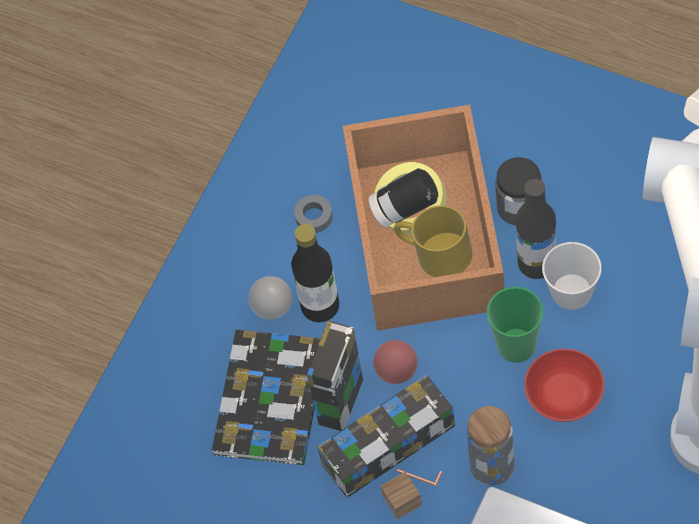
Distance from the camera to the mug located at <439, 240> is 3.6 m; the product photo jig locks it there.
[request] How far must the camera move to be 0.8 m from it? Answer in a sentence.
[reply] That would be 2.8 m.
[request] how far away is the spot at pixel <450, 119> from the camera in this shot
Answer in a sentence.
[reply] In camera coordinates, the spot at pixel <450, 119> has a depth of 3.62 m.
